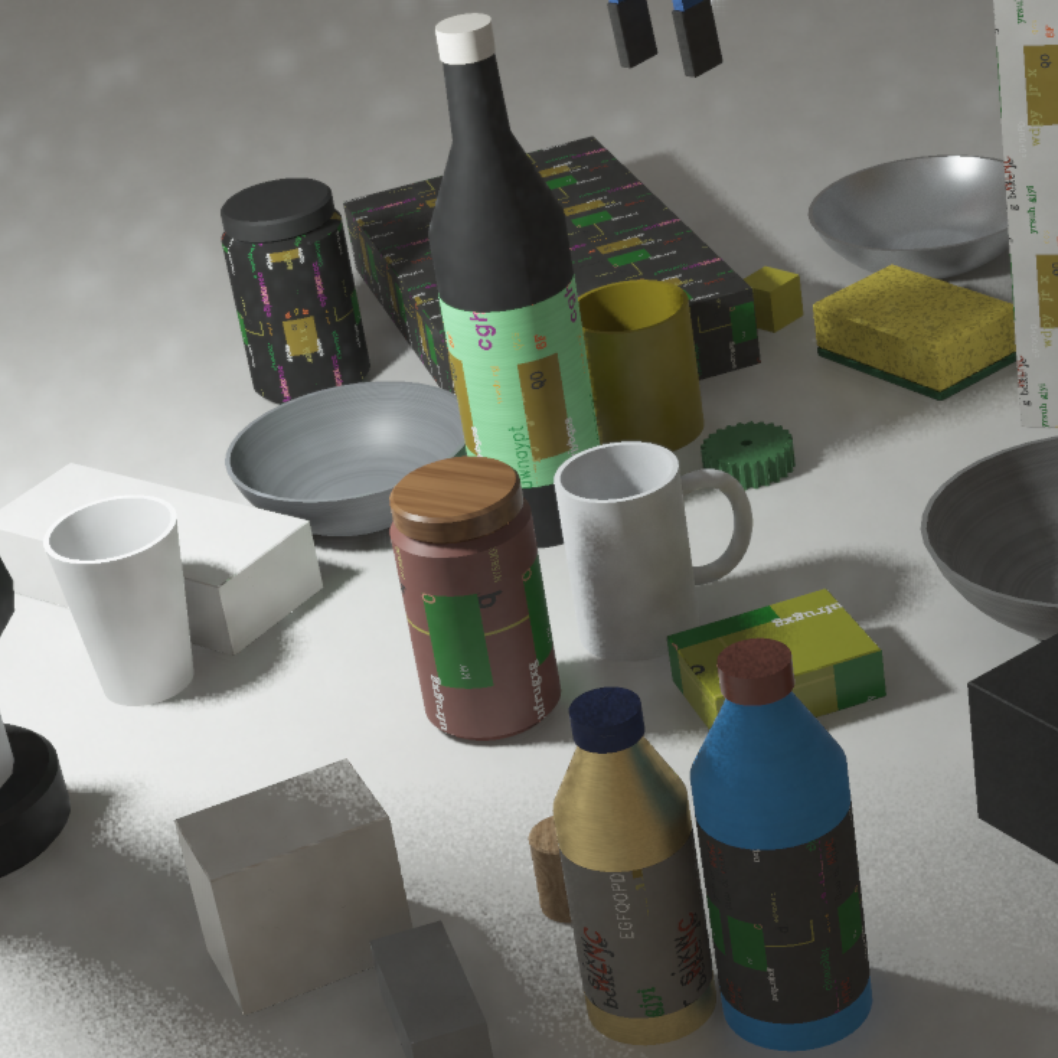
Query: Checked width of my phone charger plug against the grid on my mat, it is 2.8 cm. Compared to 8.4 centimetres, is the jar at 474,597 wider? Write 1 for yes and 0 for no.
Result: 0
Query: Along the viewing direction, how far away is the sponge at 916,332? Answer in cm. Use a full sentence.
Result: Relative to the camera, the sponge at 916,332 sits at a depth of 164.4 centimetres.
